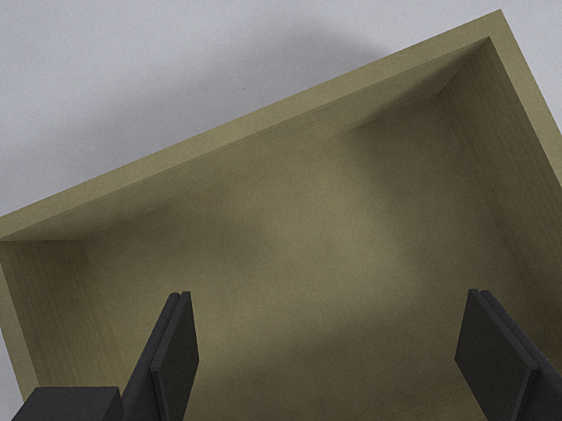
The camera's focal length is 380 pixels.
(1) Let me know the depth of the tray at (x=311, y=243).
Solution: 6.1 inches
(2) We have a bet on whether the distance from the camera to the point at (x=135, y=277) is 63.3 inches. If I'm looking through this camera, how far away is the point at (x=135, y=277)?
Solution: 6.2 inches
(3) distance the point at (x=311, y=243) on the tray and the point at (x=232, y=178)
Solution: 1.7 inches
